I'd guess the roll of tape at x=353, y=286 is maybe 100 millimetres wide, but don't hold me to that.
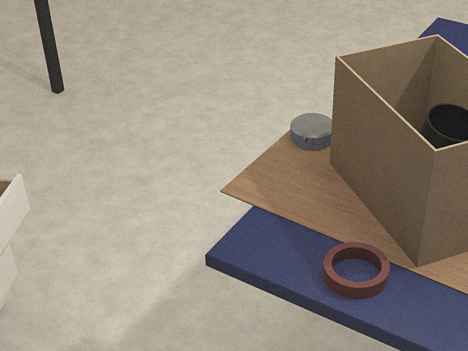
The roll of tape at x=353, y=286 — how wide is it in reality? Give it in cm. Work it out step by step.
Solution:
Depth ≈ 115.6 cm
Edges: (323, 270), (389, 270)
Size in the image = 389 − 323 = 66 px
Focal length ≈ 770 px
Actual size = depth × size in the image ÷ focal length = 115.6 × 66 ÷ 770 = 9.9 cm
